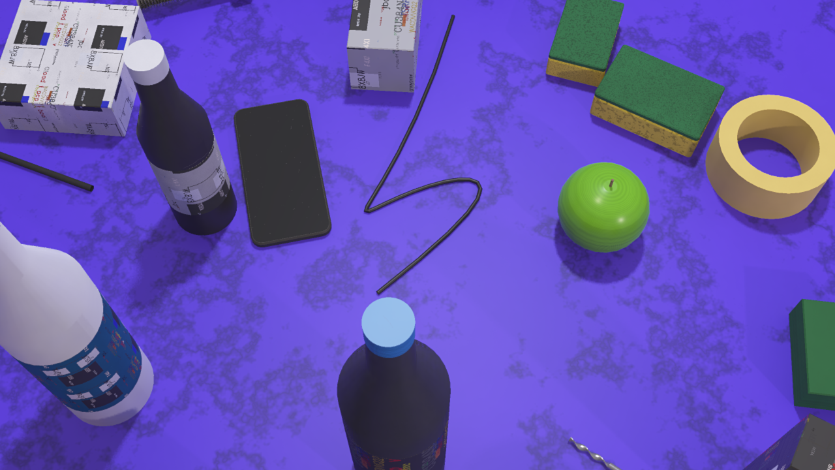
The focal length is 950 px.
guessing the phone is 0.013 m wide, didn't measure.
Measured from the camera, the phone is 0.922 m away.
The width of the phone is 0.075 m.
